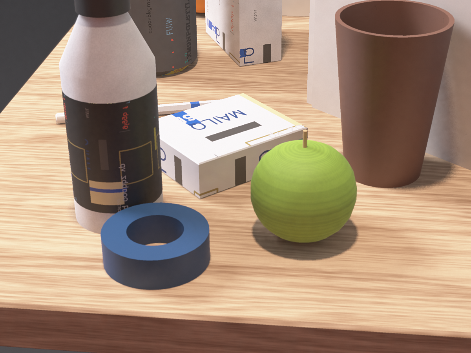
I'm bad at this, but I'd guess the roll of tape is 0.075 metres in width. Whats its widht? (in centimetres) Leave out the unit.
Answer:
5.8
